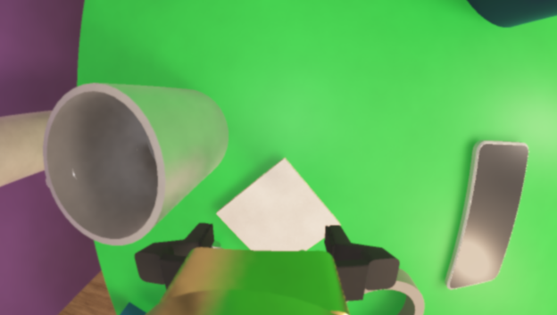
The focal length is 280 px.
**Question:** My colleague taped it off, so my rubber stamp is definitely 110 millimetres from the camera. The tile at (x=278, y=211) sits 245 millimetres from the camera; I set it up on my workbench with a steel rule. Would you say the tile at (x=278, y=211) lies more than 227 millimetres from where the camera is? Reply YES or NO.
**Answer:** YES

